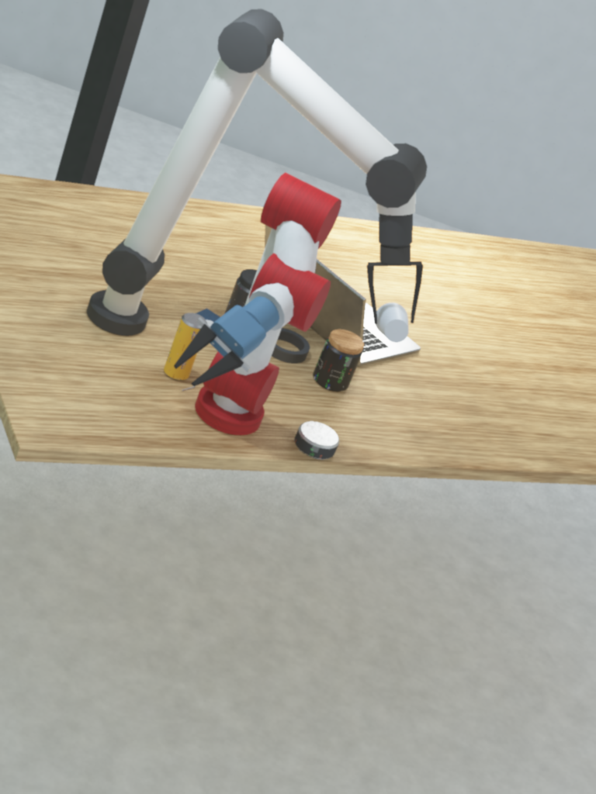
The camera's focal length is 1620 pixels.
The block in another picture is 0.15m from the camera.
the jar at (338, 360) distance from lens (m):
3.36
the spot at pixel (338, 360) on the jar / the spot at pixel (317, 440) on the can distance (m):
0.26
